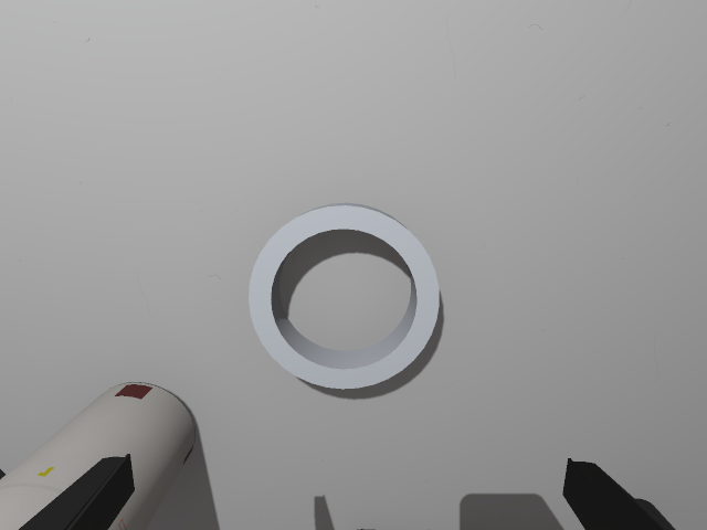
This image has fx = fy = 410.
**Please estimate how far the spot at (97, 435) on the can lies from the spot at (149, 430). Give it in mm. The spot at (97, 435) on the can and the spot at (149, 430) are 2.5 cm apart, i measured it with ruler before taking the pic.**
The Euclidean distance from the spot at (97, 435) on the can to the spot at (149, 430) measures 25 mm.

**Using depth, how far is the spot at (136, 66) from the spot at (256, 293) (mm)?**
From the spot at (136, 66) to the spot at (256, 293) it is 134 mm.

